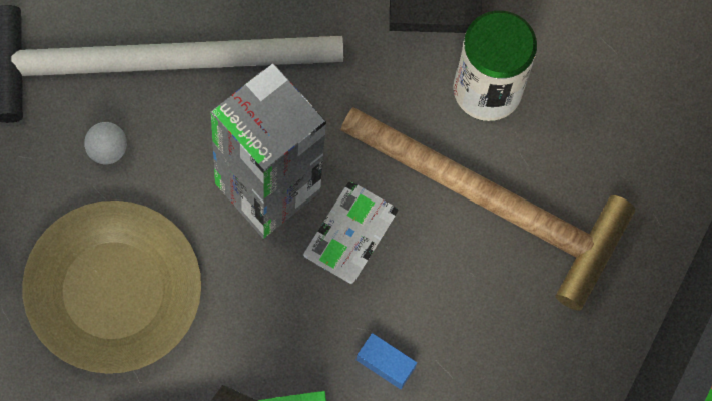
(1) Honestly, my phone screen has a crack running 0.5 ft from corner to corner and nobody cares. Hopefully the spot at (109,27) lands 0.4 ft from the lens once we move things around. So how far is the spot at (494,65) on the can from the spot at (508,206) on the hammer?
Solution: approx. 0.5 ft
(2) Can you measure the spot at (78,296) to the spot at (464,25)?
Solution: approx. 1.5 ft
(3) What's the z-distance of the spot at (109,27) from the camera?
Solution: approx. 6.8 ft
